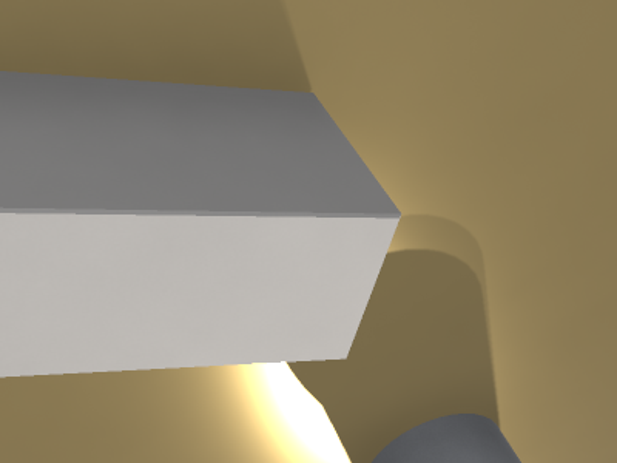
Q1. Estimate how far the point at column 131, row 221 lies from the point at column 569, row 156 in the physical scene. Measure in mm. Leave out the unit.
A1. 196

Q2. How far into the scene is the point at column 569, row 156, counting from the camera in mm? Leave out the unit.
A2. 300

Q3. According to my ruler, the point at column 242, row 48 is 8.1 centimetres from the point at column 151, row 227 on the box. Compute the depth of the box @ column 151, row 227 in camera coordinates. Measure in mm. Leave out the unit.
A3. 169

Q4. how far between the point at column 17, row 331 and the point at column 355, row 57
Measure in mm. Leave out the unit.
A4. 134

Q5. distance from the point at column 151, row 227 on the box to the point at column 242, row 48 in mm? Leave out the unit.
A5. 81

